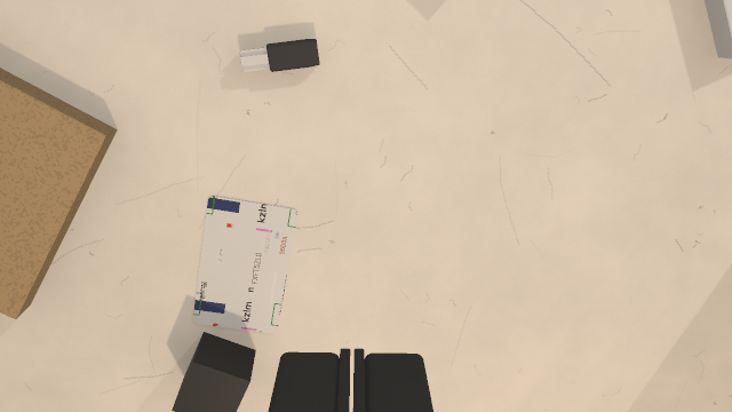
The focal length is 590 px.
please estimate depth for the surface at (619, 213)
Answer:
0.38 m
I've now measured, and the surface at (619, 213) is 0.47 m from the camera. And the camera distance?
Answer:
0.47 m
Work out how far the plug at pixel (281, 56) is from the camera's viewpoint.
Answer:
0.399 m
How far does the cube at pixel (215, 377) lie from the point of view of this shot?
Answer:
0.433 m
